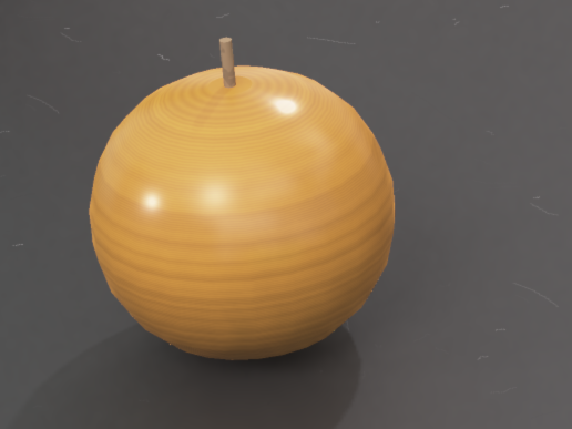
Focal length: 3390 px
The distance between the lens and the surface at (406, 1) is 0.87 metres.
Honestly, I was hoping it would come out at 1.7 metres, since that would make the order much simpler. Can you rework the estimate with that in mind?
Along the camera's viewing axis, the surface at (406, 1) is 0.87 metres out.
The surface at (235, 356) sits 0.69 metres from the camera.
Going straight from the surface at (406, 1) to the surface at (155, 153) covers 0.2 metres.
